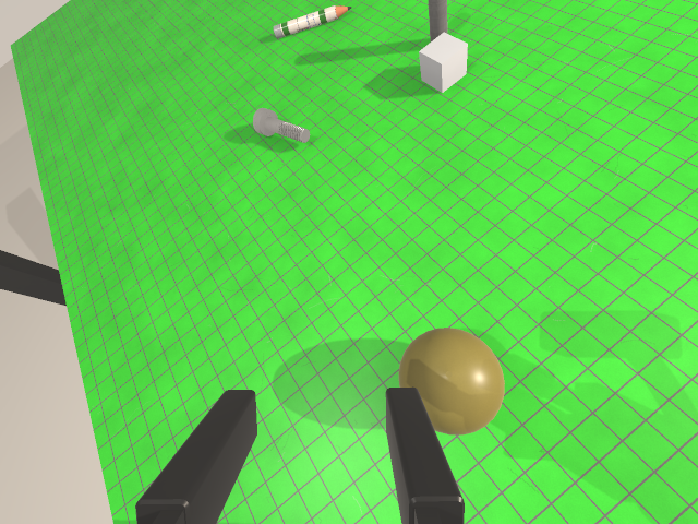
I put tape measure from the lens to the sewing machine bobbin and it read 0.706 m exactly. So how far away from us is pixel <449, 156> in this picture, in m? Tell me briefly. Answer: The range from the camera to pixel <449, 156> is 0.324 m.
